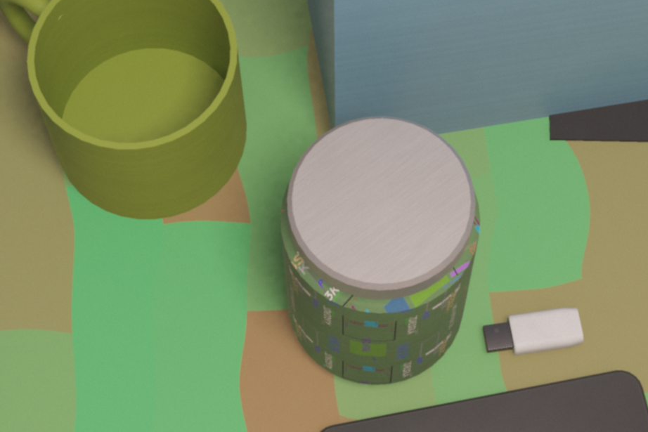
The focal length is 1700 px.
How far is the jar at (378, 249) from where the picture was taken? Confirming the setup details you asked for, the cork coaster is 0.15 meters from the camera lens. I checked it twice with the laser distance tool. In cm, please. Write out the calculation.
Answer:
Actual span ≈ 7.8 cm
Edge pixels: (283, 256), (477, 244)
Span in the image = √((477 - 283)² + (256 - 244)²) = 194 px
Depth = focal length × actual span / span in the image = 1700 × 7.8 / 194 = 68.4 cm
